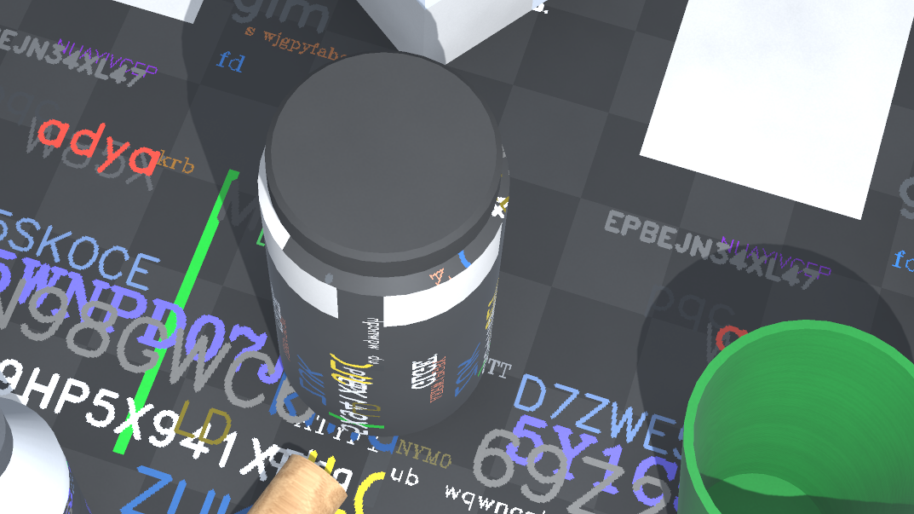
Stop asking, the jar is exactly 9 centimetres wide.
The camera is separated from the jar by 68 centimetres.
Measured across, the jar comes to 9 centimetres.
